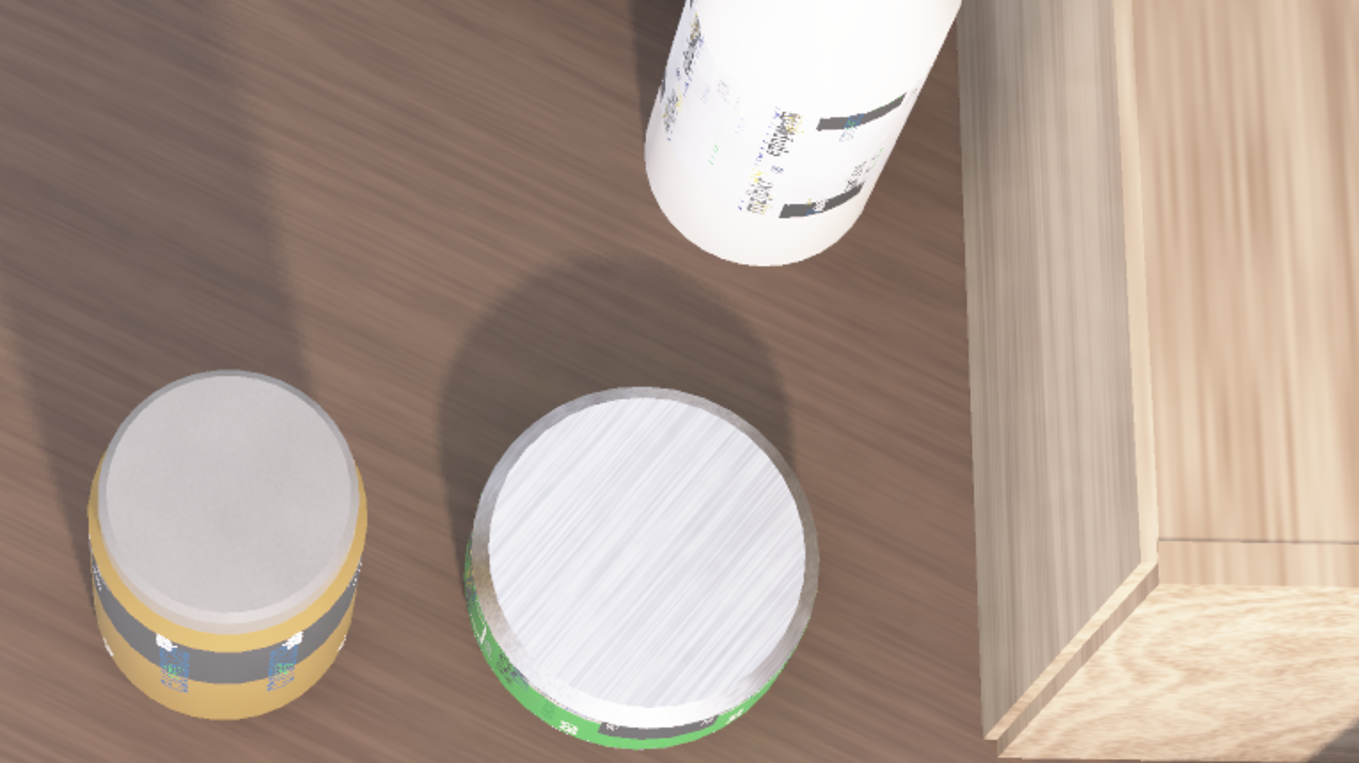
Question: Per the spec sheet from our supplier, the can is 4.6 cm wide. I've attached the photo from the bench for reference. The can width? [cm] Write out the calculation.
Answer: Real span ≈ 4.6 cm (as stated)
No estimate is needed, so the answer is 4.6 cm.
